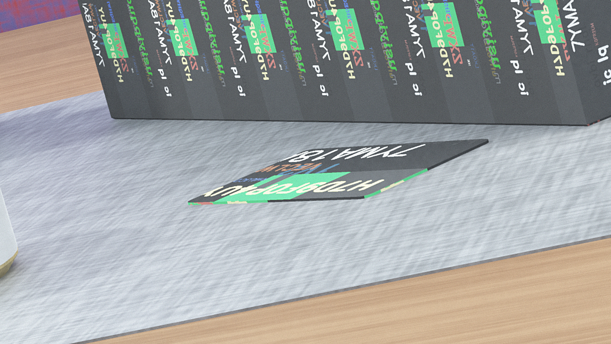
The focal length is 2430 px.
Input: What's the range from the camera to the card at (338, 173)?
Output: 739 millimetres
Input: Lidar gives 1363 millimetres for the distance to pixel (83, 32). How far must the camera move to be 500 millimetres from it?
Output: 863 millimetres
